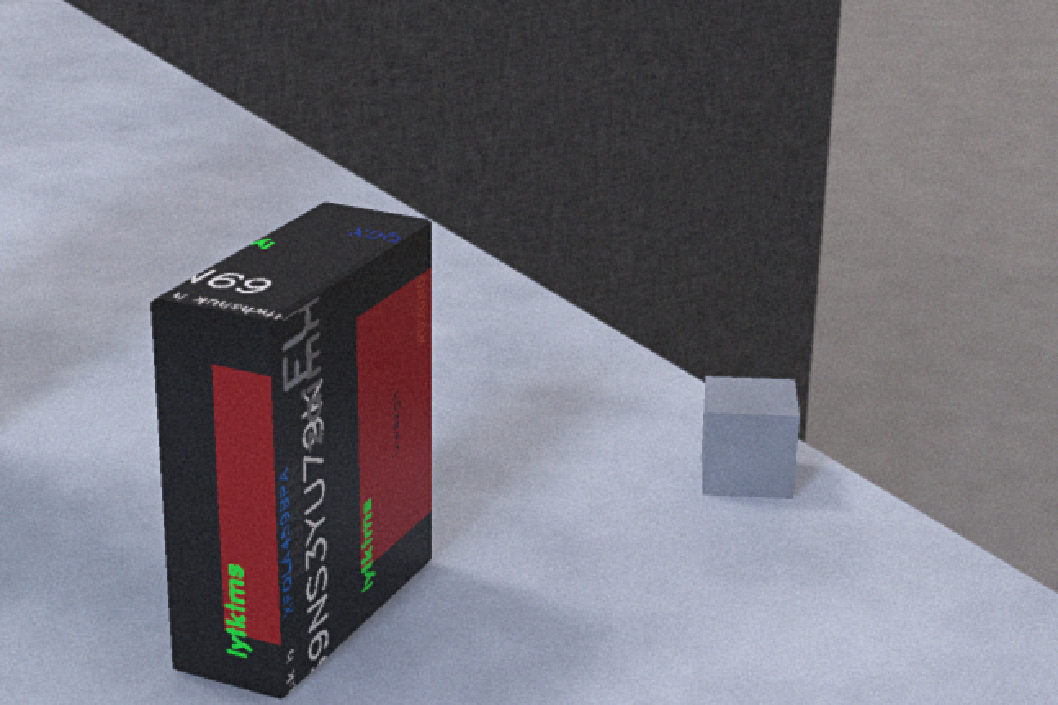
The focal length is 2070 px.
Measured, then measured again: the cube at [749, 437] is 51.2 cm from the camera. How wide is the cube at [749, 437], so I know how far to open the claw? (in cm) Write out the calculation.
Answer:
Distance = 51.2 cm, as given
Endpoints: (702, 435), (797, 439)
Apparent size = sqrt((797 - 702)^2 + (439 - 435)^2) = 95 px
True size = distance * apparent size / focal length = 51.2 * 95 / 2070 = 2.3 cm
